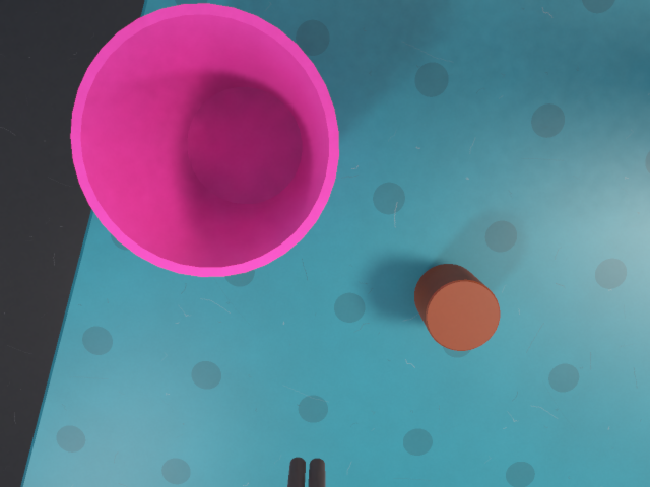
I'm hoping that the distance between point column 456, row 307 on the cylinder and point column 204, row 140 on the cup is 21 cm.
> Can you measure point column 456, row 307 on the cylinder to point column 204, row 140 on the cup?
12.9 cm
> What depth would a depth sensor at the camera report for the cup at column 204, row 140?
22.9 cm
